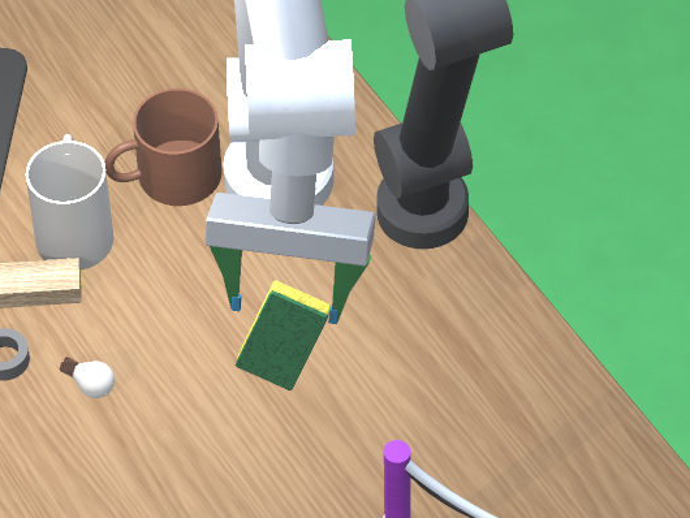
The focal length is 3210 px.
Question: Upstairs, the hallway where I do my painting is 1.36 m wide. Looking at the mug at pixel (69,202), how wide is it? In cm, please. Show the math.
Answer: Distance ≈ 325.8 cm
Edge pixels: (30, 208), (108, 197)
Span in pixels = √((108 - 30)² + (208 - 197)²) = 79 px
Real span = distance · span in pixels / focal length = 325.8 · 79 / 3210 = 8.0 cm
